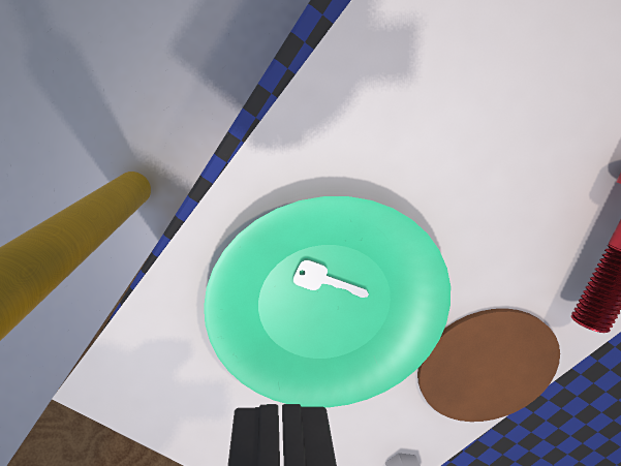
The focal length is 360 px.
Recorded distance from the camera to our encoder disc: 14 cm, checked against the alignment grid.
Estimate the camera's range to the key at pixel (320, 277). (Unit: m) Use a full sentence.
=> The z-distance from the camera to the key at pixel (320, 277) is 0.228 meters.
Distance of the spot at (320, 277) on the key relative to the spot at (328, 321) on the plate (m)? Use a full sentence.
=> Between the spot at (328, 321) on the plate and the spot at (320, 277) on the key, the distance is 0.036 meters.
